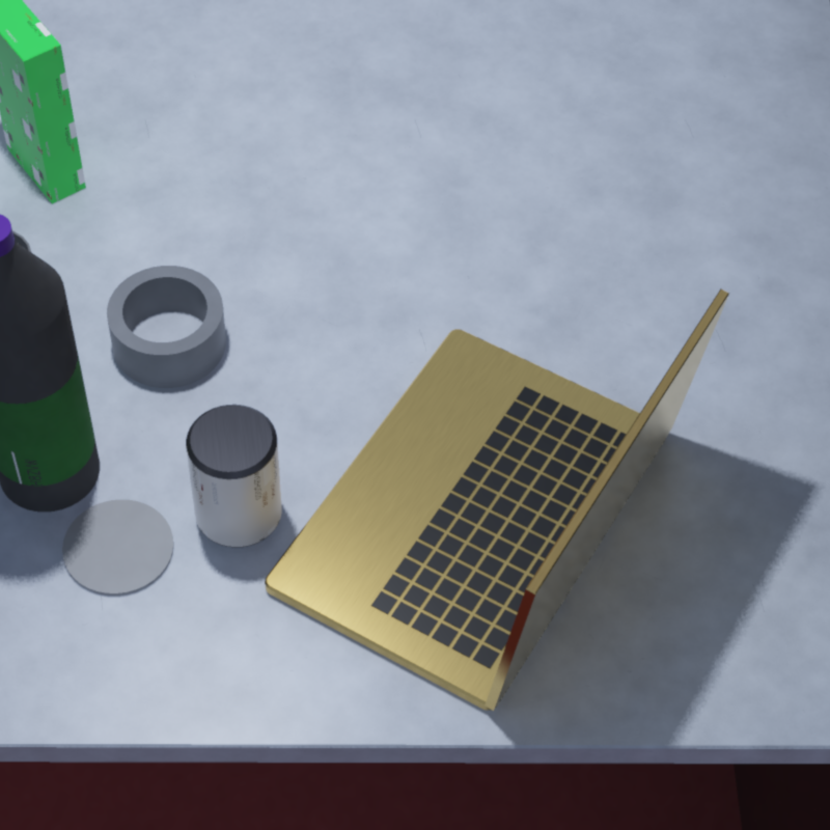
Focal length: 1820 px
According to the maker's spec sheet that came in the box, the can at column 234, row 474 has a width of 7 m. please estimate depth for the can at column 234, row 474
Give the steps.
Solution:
7 m can't be right, so I'll go by the picture.
Physical span ≈ 7.2 cm
Edges: (190, 478), (279, 473)
Span in the image = √((279 - 190)² + (478 - 473)²) = 89 px
Distance = focal length · physical span / span in the image = 1820 · 7.2 / 89 = 147.2 cm
